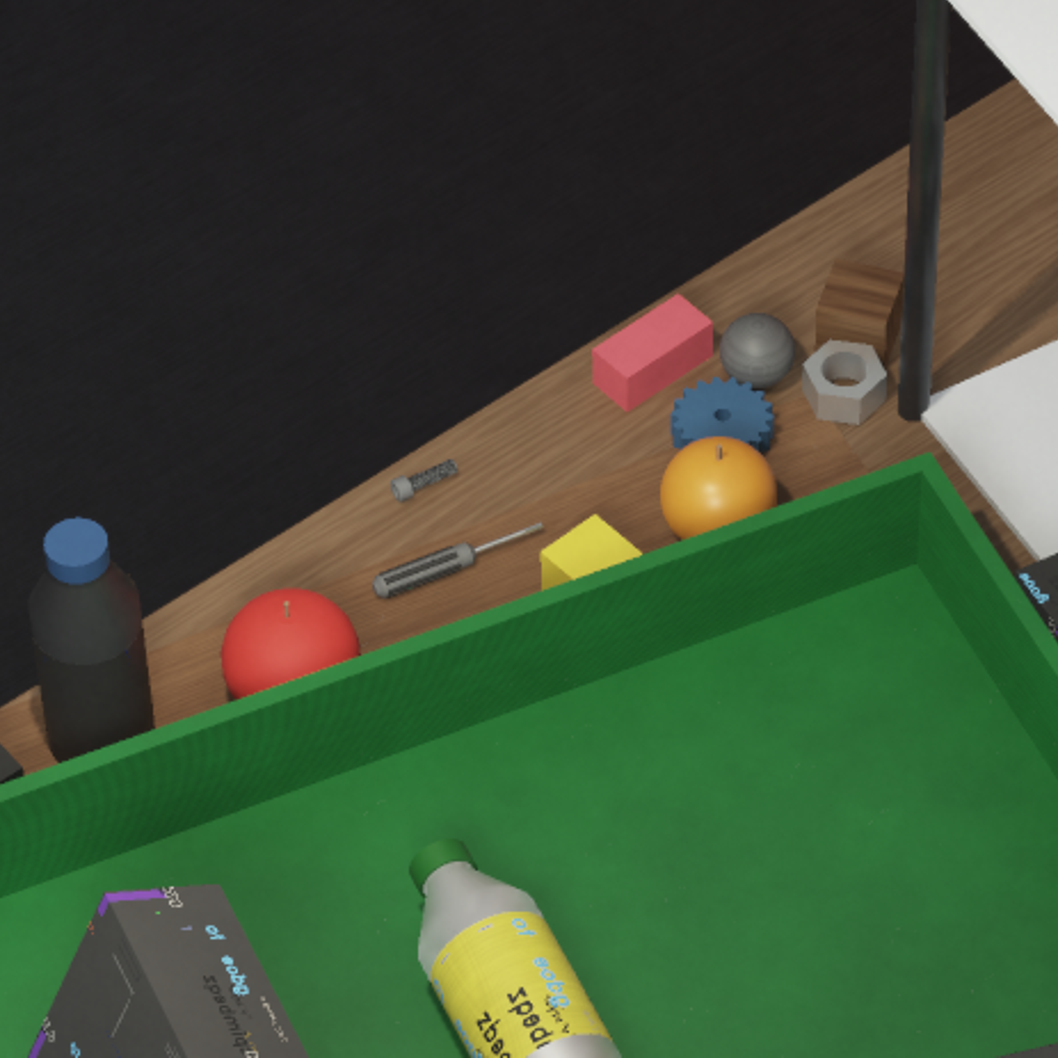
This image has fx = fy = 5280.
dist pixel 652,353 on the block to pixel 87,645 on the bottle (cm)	38
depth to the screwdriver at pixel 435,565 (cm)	267
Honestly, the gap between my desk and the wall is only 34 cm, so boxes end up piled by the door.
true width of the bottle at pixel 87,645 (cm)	5
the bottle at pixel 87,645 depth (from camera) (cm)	251
